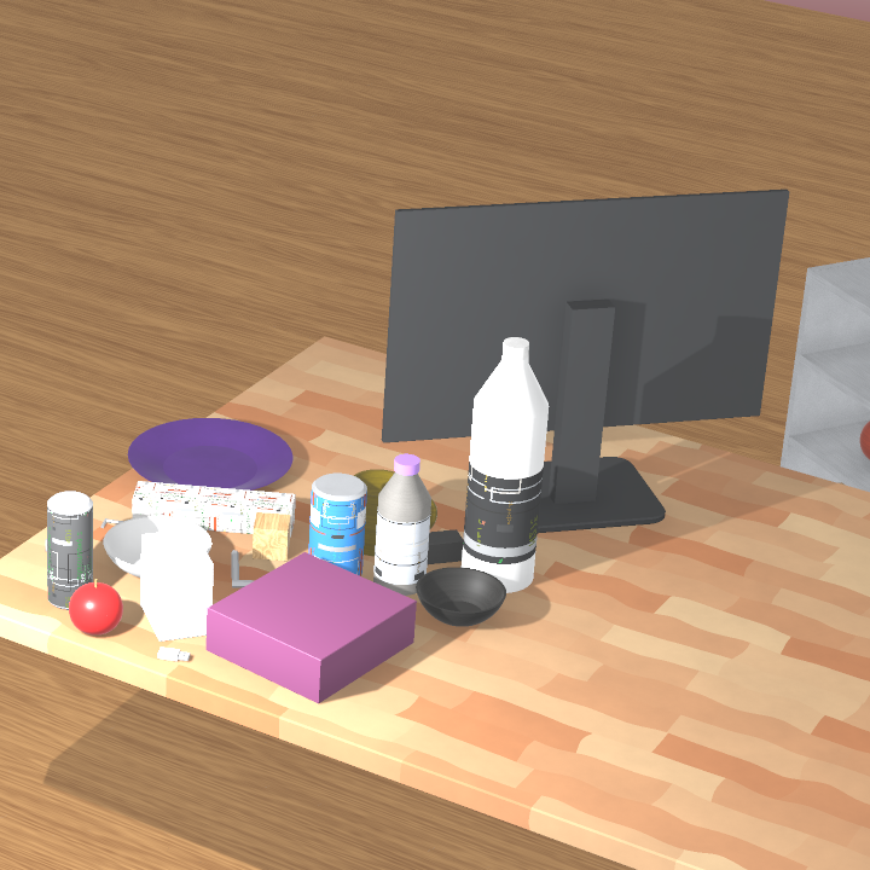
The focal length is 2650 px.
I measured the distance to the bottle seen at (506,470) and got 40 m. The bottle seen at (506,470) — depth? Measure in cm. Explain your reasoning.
40 m can't be right, so I'll go by the picture.
Real size ≈ 29.8 cm
Edge pixels: (496, 577), (517, 337)
Size in the image = √((517 − 496)² + (577 − 337)²) = 241 px
Distance = focal length × real size ÷ size in the image = 2650 × 29.8 ÷ 241 = 327.7 cm
